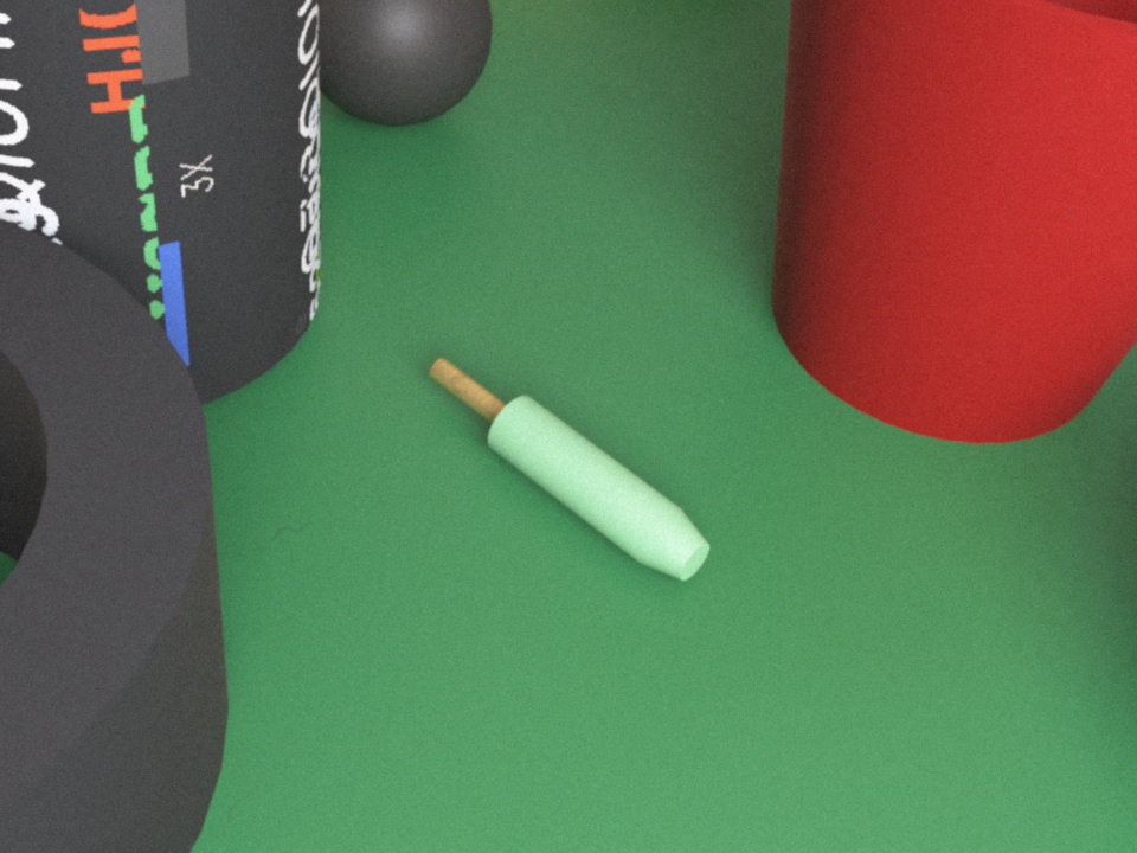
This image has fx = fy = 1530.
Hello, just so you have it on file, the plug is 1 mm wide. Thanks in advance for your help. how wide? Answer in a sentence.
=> 1 mm can't be right. It looks like about 1 centimeter.
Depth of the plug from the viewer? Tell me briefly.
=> 24.2 centimeters or so.
